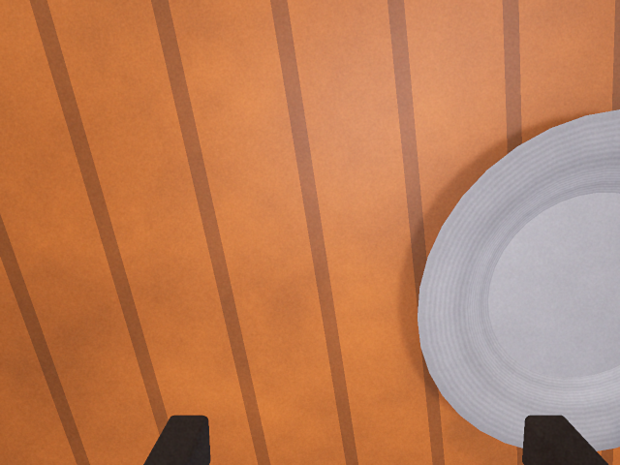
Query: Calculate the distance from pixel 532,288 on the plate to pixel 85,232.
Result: approximately 0.207 metres
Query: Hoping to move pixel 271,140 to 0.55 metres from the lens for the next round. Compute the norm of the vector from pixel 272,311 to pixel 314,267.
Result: approximately 0.03 metres
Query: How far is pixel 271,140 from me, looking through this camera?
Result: approximately 0.204 metres
